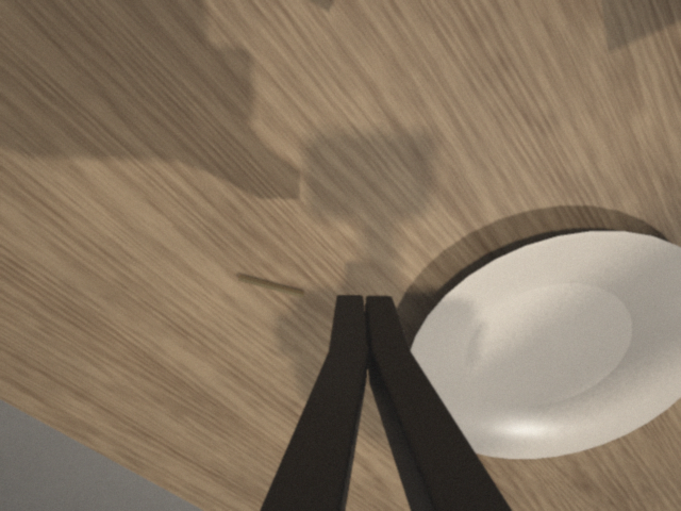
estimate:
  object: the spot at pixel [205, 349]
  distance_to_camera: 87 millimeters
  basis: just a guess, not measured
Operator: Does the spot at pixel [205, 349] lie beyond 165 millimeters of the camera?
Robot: Yes
